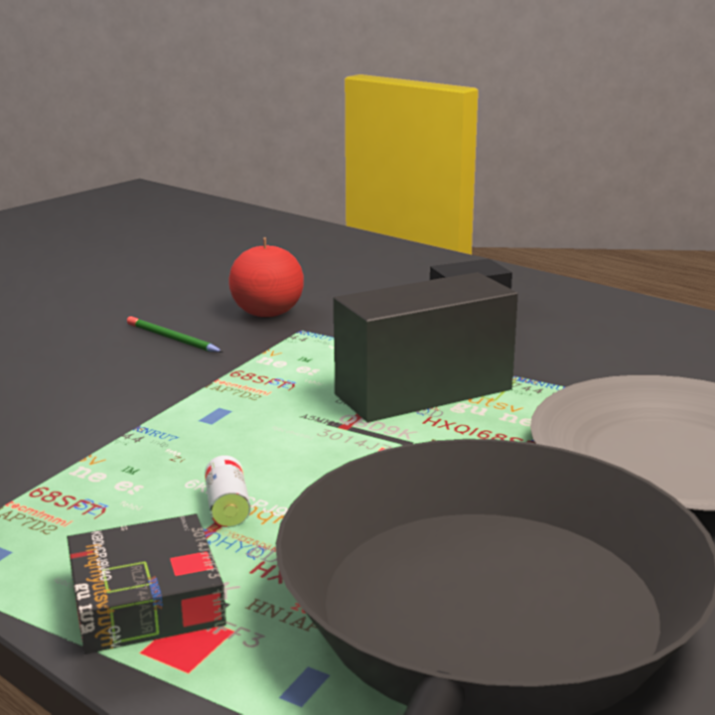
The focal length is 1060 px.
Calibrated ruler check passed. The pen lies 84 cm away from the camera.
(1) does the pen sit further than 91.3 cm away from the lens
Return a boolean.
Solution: false
